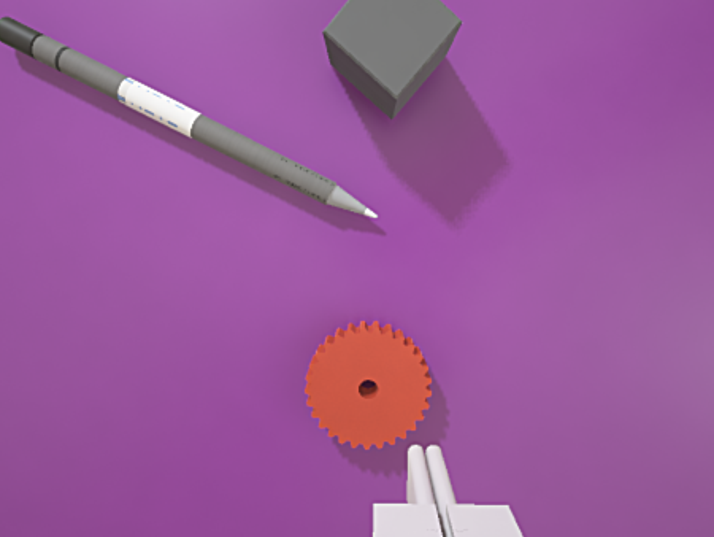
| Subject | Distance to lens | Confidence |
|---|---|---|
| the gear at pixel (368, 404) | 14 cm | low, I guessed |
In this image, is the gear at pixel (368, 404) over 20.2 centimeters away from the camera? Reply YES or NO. NO
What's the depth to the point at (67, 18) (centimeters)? 16.5 centimeters
